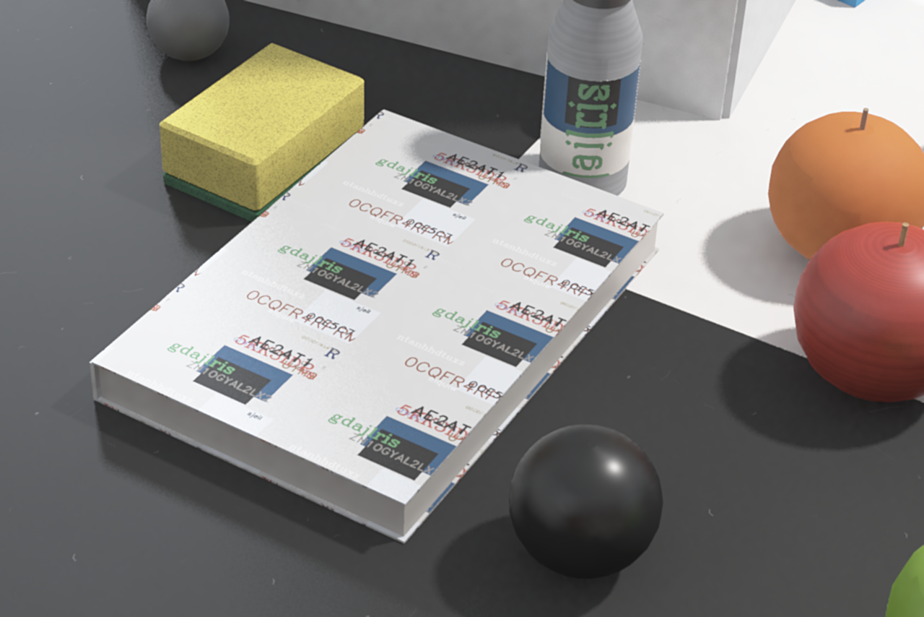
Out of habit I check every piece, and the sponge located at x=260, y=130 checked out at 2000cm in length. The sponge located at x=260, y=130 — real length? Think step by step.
2000cm can't be right, so I'll go by the picture.
Depth ≈ 93.5 cm
Edge pixels: (183, 192), (330, 65)
Span in pixels = √((330 - 183)² + (192 - 65)²) = 194 px
Focal length ≈ 2000 px
True span = depth · span in pixels / focal length = 93.5 · 194 / 2000 = 9.1 cm
